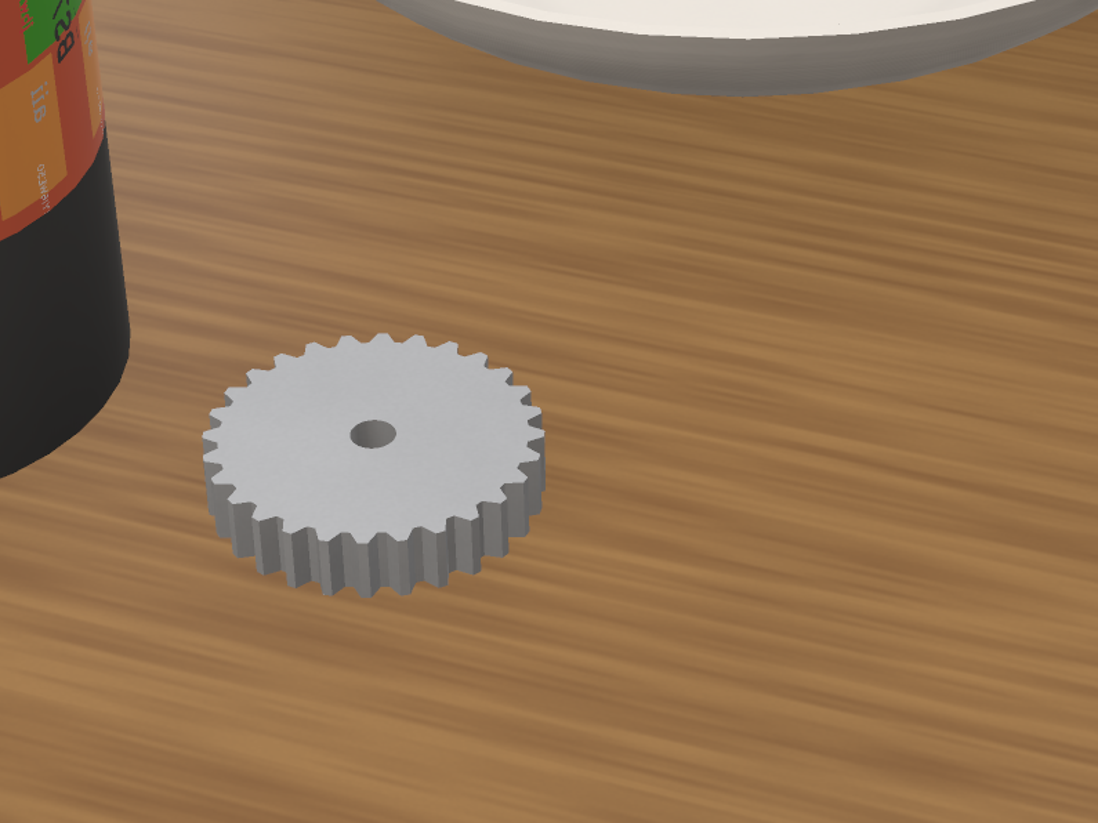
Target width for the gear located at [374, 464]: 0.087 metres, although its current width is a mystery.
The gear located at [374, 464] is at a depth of 0.477 metres.
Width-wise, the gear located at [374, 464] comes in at 0.049 metres.
